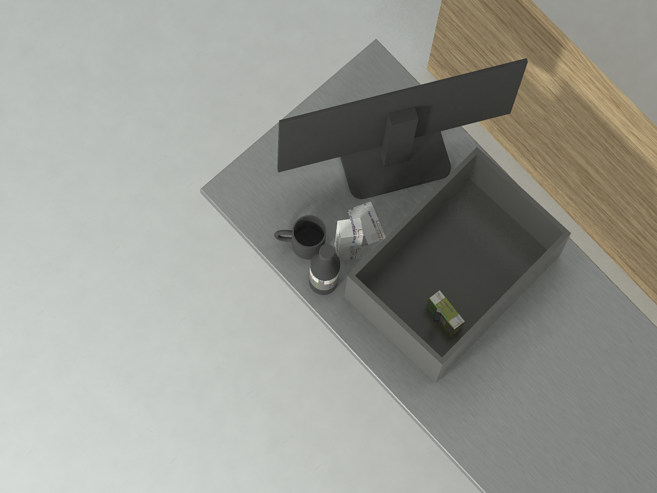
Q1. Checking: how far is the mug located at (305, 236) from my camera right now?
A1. About 4.62 m.

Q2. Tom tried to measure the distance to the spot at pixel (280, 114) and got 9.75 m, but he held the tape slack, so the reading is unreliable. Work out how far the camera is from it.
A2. About 5.35 m.

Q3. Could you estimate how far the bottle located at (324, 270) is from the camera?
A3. About 4.44 m.

